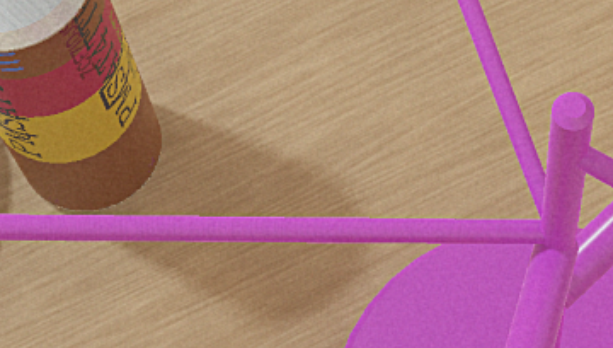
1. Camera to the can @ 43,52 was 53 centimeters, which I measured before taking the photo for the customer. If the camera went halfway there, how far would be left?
26.5 centimeters
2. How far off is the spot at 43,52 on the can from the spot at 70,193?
10.6 centimeters
